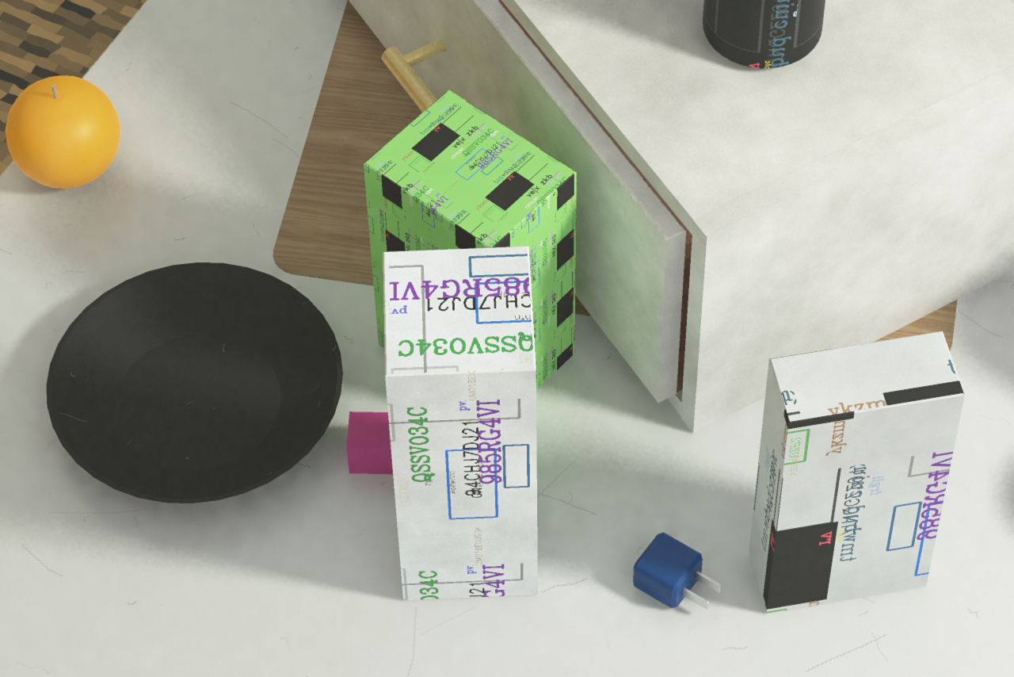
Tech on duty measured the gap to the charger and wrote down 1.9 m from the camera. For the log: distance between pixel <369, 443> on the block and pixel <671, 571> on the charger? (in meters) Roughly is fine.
0.2 m
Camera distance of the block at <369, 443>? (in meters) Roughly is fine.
2 m
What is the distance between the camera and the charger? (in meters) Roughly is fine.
1.9 m
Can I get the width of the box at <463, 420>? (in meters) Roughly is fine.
0.1 m
